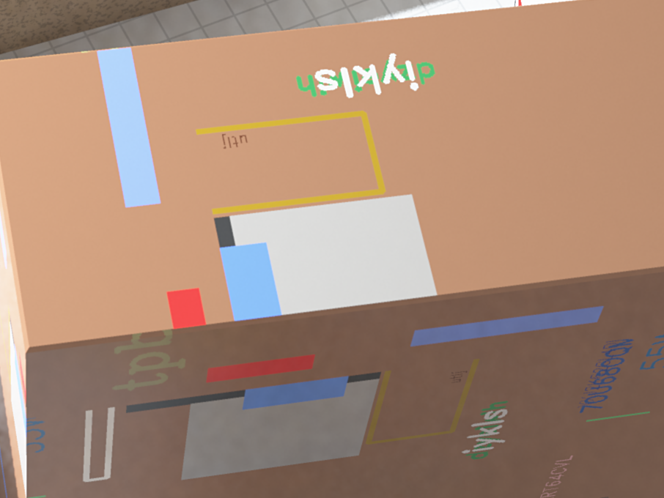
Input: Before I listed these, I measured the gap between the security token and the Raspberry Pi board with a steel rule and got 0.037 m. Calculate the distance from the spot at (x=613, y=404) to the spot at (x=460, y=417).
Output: Approx. 0.035 m.
